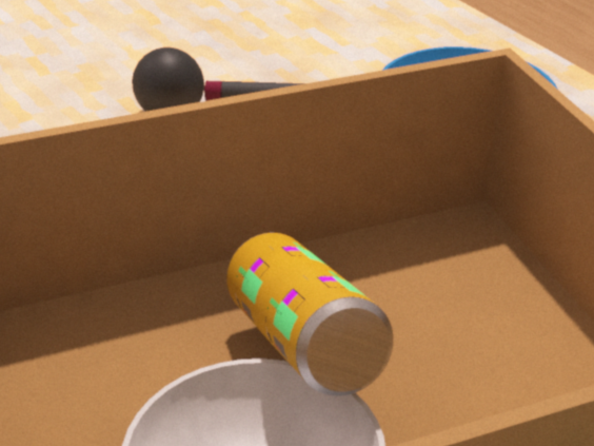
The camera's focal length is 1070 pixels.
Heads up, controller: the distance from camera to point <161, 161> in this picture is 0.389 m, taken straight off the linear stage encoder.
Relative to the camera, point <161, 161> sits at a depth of 0.389 m.
